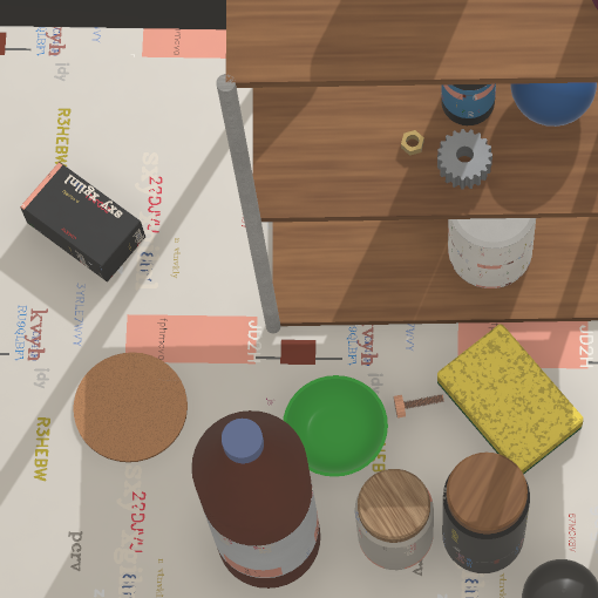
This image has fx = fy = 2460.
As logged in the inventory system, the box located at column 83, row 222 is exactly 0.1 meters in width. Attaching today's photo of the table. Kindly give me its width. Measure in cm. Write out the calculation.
True size = 10.0 cm, as given
No estimate is needed, so the answer is 10.0 cm.
